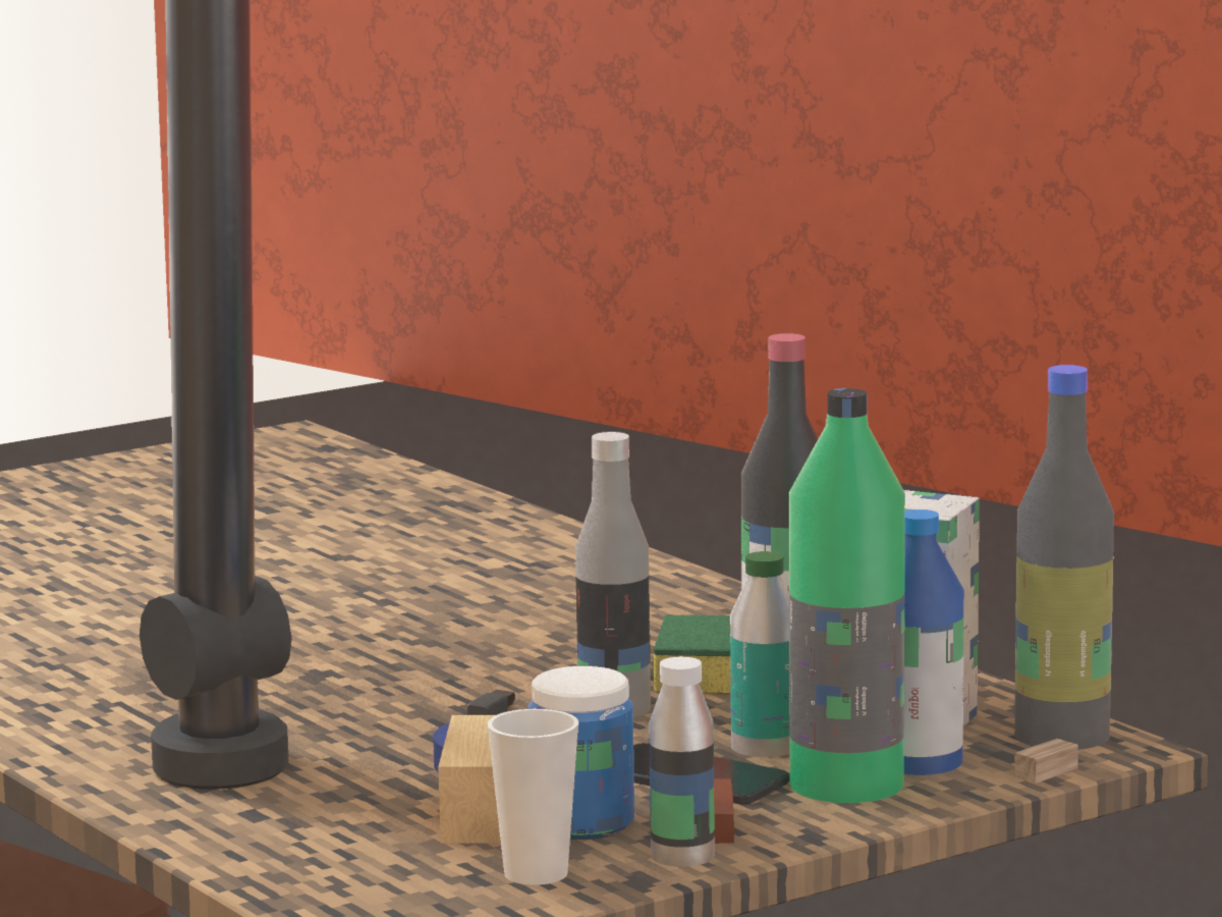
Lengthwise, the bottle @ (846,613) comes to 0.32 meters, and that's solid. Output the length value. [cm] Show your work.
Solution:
Actual span: about 32.0 cm, as given
Answer: 32.0 cm
